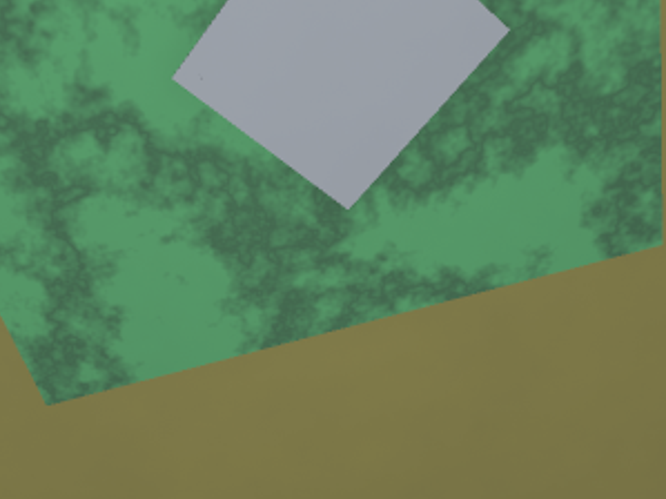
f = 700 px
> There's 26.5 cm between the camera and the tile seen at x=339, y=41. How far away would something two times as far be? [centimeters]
53 cm
